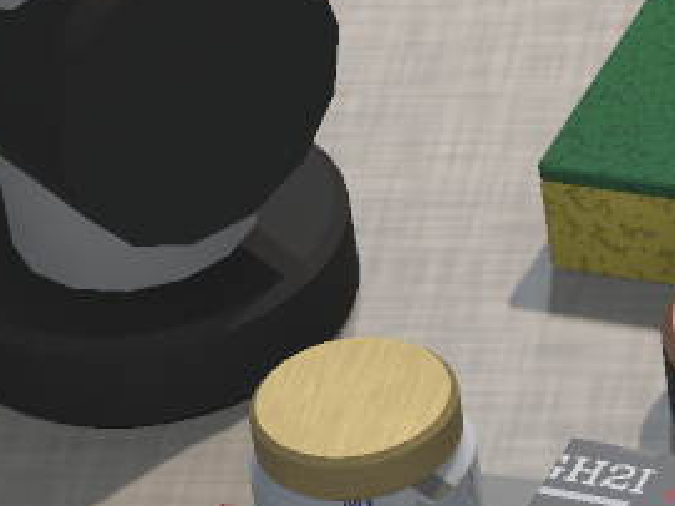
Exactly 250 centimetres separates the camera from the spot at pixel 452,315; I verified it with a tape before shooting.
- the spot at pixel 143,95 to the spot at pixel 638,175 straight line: 22 centimetres
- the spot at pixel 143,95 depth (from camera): 238 centimetres
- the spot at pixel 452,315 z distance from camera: 250 centimetres
